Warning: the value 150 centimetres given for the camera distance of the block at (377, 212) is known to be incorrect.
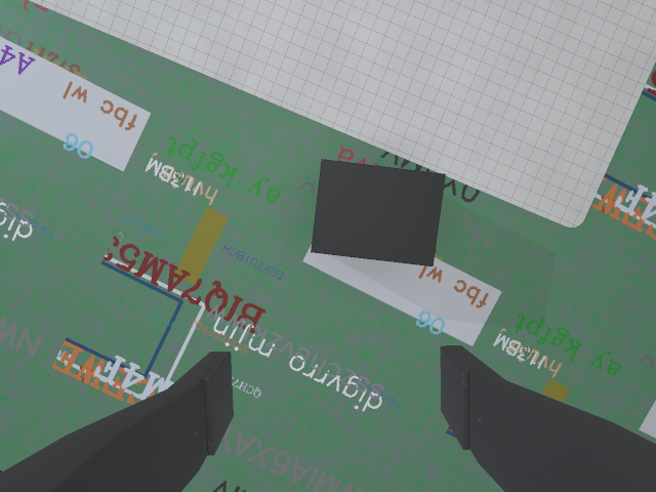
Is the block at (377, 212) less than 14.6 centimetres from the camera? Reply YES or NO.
NO
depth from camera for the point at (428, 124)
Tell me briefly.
25.1 centimetres or so.
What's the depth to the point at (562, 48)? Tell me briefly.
The depth is 24.9 centimetres.
